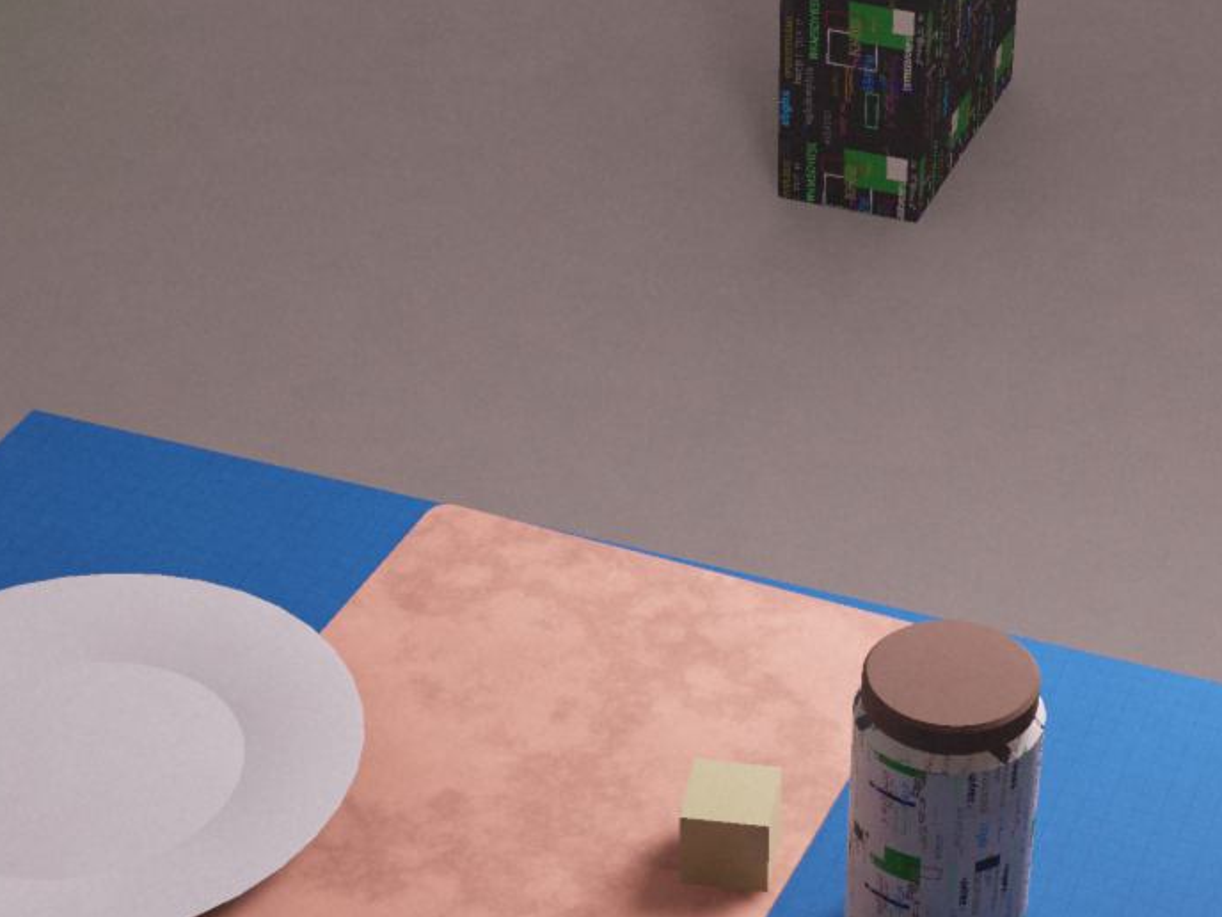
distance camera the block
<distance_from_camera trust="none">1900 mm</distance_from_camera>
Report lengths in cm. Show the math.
Real span ≈ 4.2 cm
Edge pixels: (682, 820), (779, 830)
Span in pixels = sqrt((779 - 682)^2 + (830 - 820)^2) = 98 px
Focal length ≈ 2690 px
Distance from the camera = focal length * real span / span in pixels = 2690 * 4.2 / 98 = 115.3 cm
